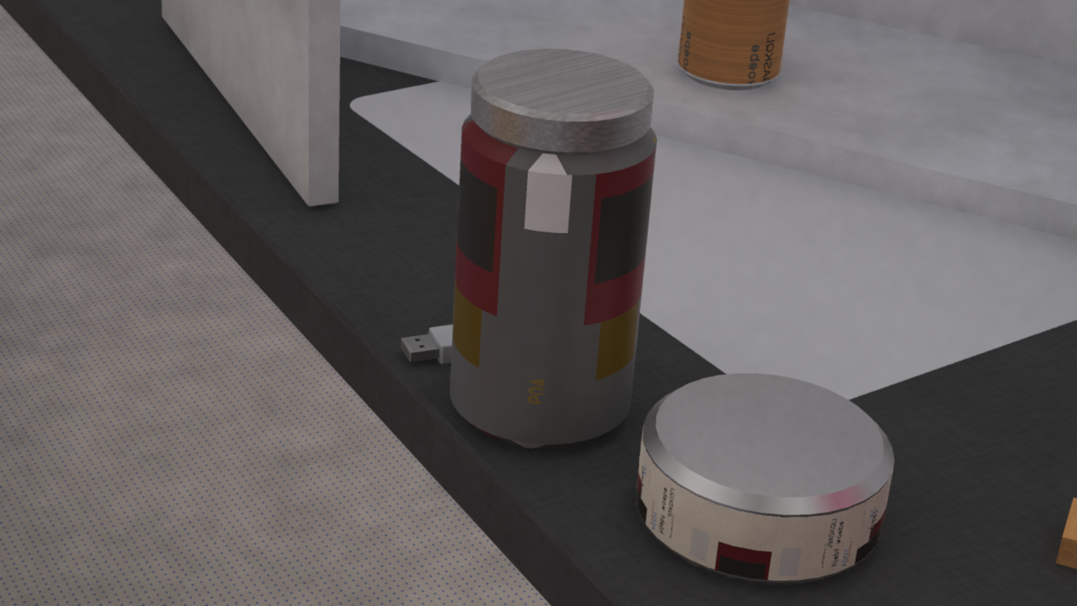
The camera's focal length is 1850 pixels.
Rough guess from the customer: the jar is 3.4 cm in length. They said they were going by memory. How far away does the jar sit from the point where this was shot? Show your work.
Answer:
True span ≈ 14.2 cm
Edges: (540, 449), (564, 49)
Apparent span = √((564 − 540)² + (449 − 49)²) = 401 px
Distance = focal length × true span / apparent span = 1850 × 14.2 / 401 = 65.5 cm
